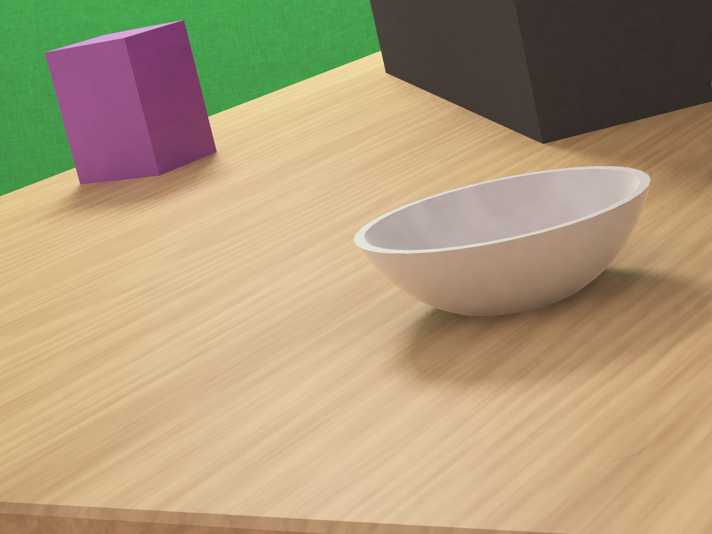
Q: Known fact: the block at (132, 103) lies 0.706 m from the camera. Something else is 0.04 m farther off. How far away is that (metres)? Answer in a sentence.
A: It works out to 0.746 m.
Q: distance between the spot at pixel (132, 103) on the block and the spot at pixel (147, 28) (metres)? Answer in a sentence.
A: I get 0.041 m.
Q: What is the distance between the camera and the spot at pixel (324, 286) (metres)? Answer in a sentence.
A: That's 0.439 m.
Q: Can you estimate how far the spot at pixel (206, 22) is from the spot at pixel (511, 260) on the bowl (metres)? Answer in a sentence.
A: It comes to 2.311 m.
